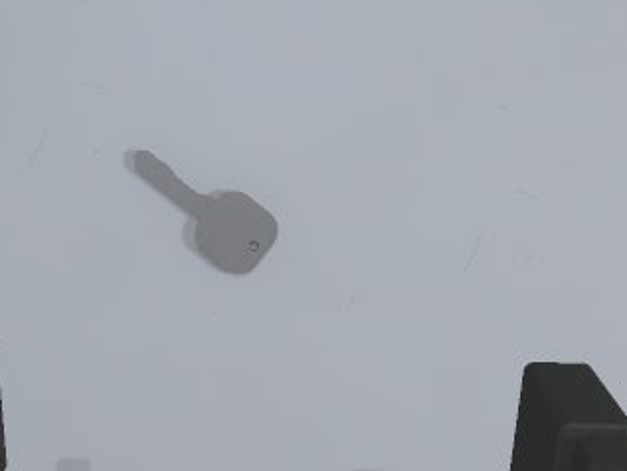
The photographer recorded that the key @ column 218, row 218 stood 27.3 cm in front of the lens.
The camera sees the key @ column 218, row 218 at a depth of 27.3 cm.
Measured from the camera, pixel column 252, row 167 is 27.7 cm away.
